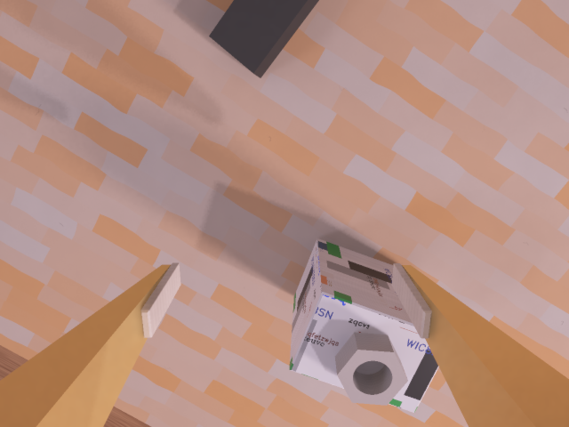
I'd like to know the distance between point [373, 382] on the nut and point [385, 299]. 3.8 centimeters
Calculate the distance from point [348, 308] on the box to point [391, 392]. 3.9 centimeters
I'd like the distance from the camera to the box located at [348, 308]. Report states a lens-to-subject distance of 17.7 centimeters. 17.7 centimeters
